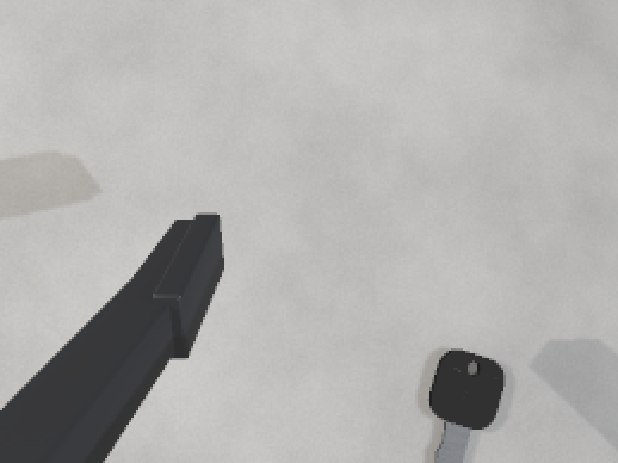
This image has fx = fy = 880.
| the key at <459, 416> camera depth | 10.5in |
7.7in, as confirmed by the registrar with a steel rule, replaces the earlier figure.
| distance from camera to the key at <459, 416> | 7.7in |
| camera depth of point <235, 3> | 7.7in |
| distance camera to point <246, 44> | 7.7in |
